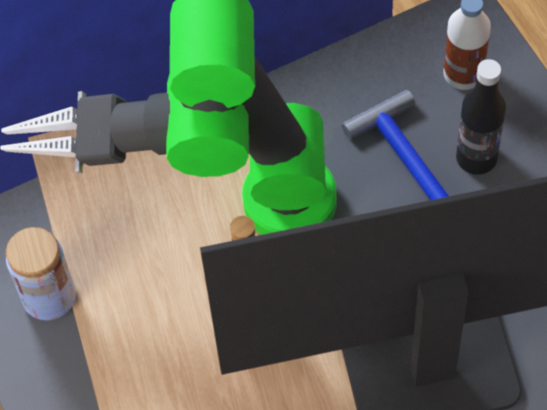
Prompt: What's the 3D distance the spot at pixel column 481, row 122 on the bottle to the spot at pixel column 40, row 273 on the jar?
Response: 62 centimetres.

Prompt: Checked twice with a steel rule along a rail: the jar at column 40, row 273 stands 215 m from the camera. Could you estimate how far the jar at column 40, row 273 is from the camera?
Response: It looks closer to 215 centimetres, so I'd double-check that 215 m.

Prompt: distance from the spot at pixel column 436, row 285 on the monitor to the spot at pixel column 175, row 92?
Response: 39 centimetres.

